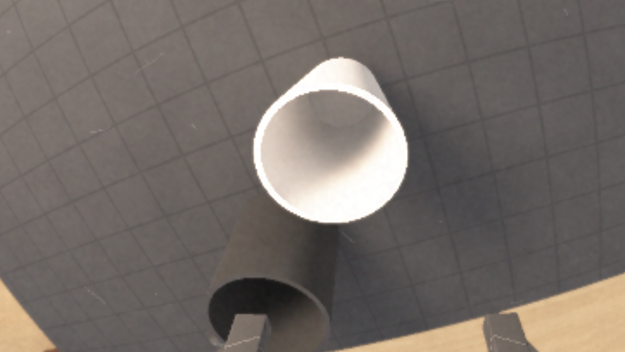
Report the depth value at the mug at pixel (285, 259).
24.9 centimeters.
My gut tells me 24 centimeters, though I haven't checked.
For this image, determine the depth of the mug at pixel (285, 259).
24.9 centimeters.
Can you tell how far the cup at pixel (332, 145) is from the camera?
26.9 centimeters.
